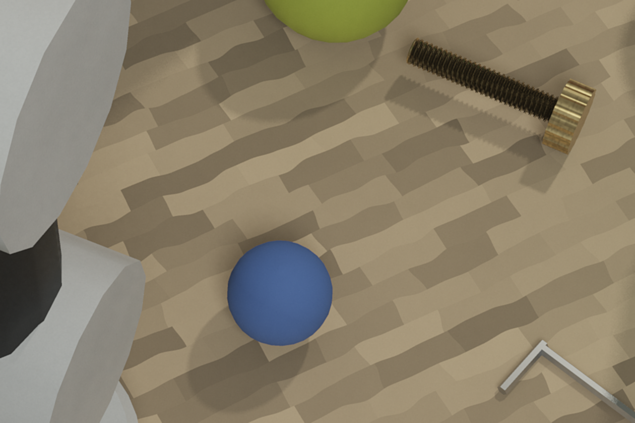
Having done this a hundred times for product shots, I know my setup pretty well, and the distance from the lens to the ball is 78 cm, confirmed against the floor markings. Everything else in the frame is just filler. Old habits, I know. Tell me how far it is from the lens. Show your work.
Depth = 78.0 cm (your figure)
No estimate is needed, so the answer is 78.0 cm.
